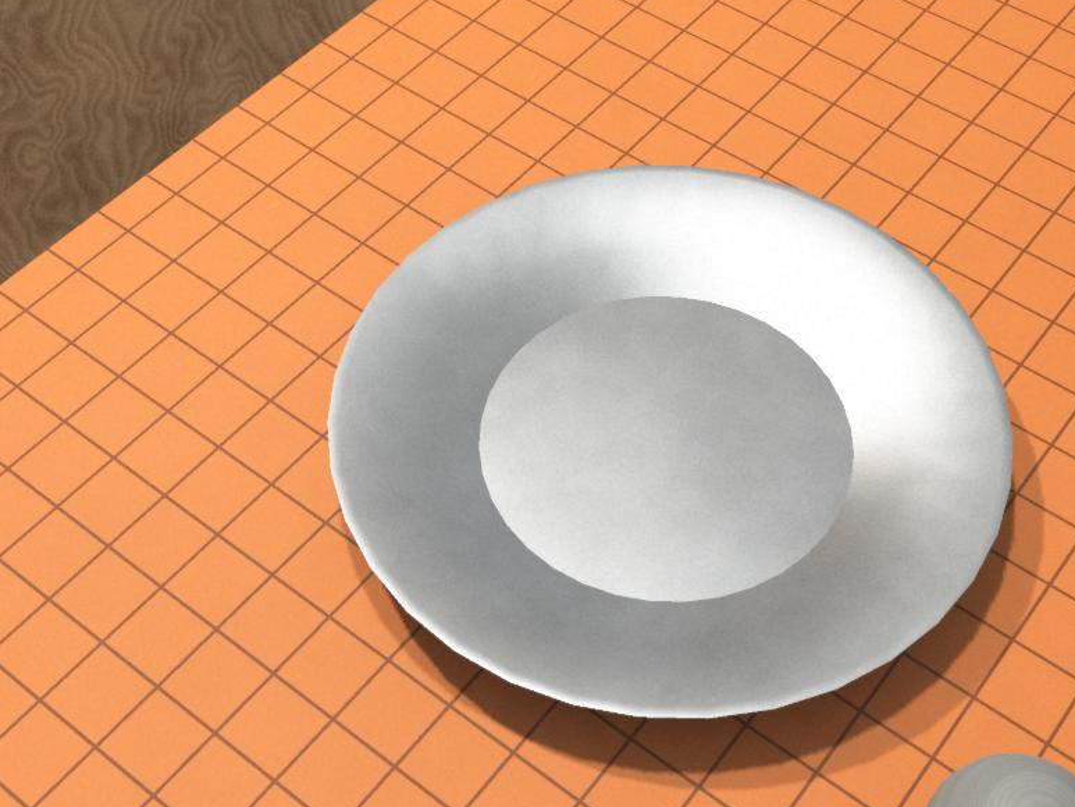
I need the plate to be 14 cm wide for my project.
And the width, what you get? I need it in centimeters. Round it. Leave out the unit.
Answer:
18
